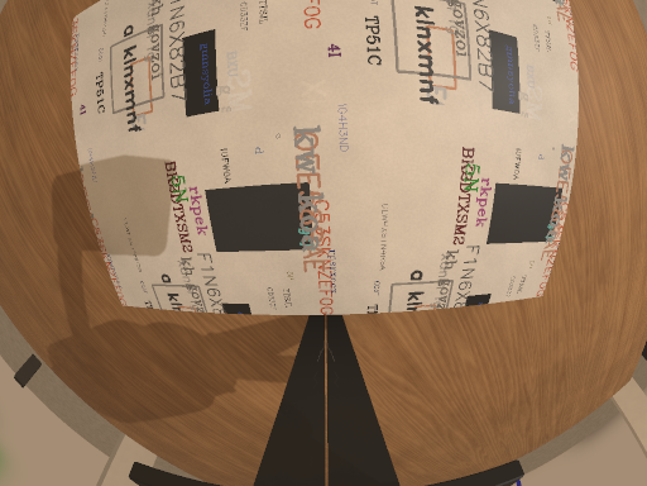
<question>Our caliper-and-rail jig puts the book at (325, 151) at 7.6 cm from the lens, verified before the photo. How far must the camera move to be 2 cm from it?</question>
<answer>It works out to 5.6 cm.</answer>
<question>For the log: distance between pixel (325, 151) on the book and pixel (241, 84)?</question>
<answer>3.1 cm</answer>
